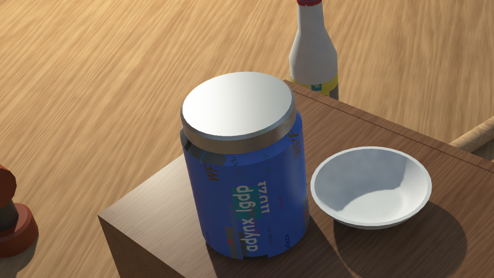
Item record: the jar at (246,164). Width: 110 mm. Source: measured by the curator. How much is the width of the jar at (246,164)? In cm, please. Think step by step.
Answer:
Real size ≈ 11.0 cm (from the question)
So the width is 11.0 cm.
